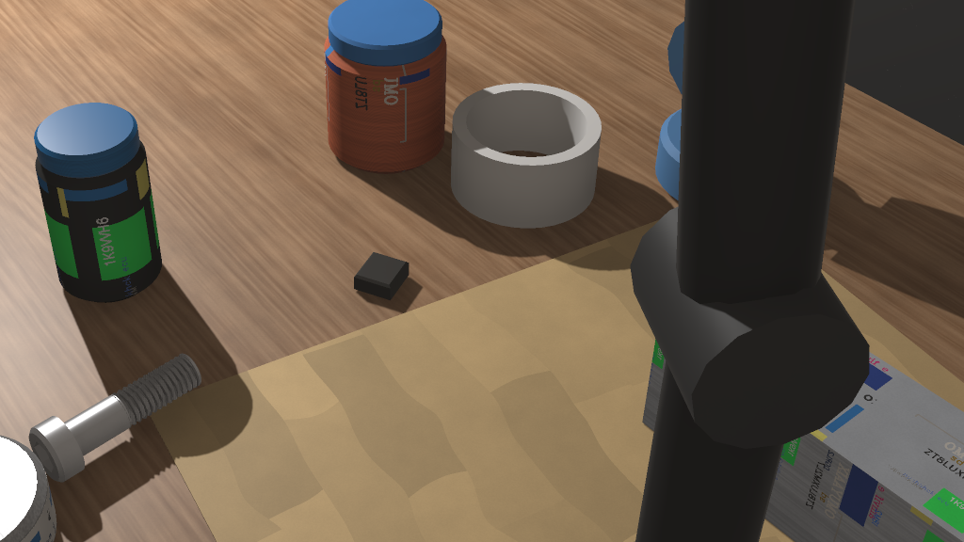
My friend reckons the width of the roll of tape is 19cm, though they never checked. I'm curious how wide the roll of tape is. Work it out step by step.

Depth ≈ 79.6 cm
Edges: (452, 150), (596, 160)
Size in pixels = √((596 − 452)² + (160 − 150)²) = 144 px
Focal length ≈ 1290 px
Physical size = depth × size in pixels / focal length = 79.6 × 144 / 1290 = 8.9 cm
